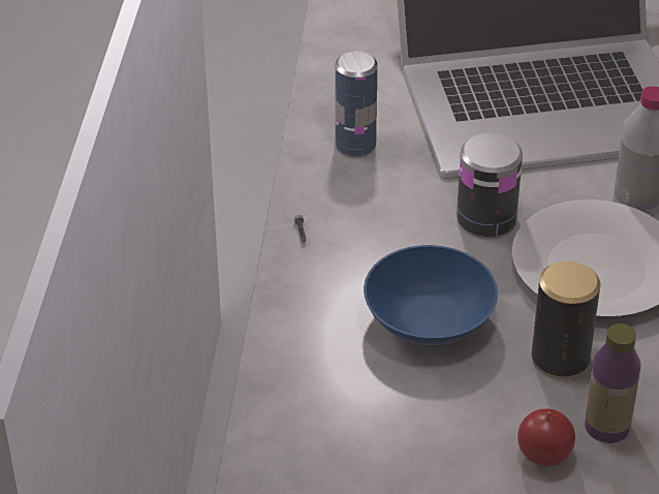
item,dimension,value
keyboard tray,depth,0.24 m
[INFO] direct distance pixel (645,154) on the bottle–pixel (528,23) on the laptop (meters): 0.4
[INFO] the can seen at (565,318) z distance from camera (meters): 1.8
